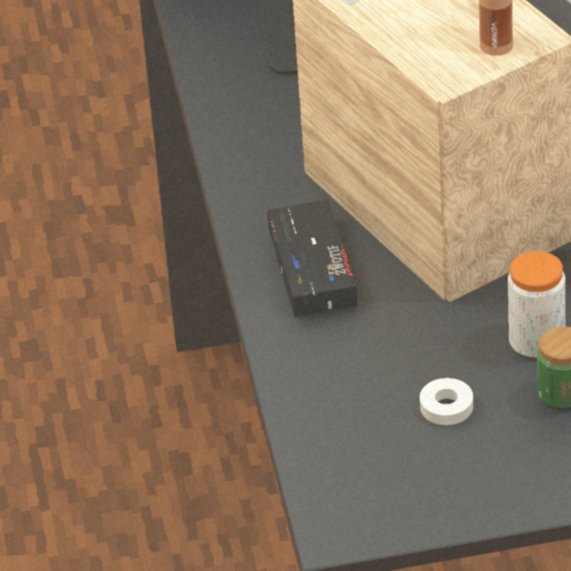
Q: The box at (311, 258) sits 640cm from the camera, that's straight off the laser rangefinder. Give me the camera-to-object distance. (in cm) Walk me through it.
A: Distance = 640.0 cm, as given
So the depth is 640.0 cm.
